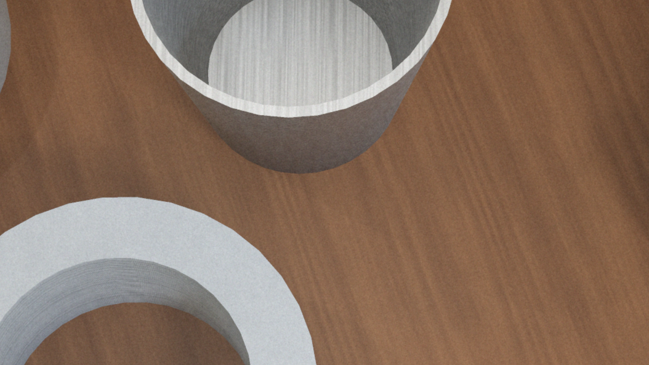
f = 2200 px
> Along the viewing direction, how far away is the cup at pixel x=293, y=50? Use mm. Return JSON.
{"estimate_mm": 682}
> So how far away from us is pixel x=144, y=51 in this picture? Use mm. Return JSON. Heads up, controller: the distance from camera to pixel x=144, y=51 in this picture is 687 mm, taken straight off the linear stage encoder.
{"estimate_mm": 687}
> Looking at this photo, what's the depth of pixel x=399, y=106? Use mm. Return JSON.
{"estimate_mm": 680}
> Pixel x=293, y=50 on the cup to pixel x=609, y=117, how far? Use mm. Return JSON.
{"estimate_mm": 100}
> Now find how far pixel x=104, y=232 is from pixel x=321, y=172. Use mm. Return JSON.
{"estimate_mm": 84}
